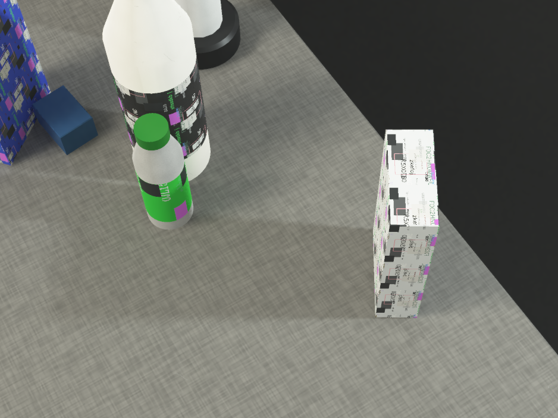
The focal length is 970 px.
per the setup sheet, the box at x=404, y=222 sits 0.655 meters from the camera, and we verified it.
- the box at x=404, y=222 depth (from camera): 0.655 meters
